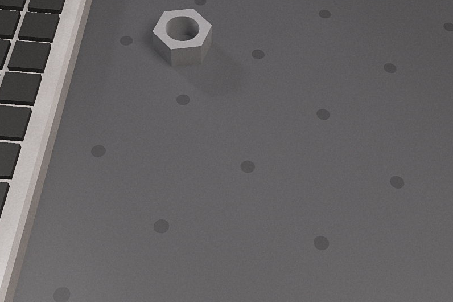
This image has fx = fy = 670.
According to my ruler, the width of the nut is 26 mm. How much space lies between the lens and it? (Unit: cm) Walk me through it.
Actual size = 2.6 cm, as given
Opposite edges: (153, 40), (211, 35)
Size in pixels = √((211 − 153)² + (40 − 35)²) = 58 px
Distance = focal length × actual size ÷ size in pixels = 670 × 2.6 ÷ 58 = 30.0 cm
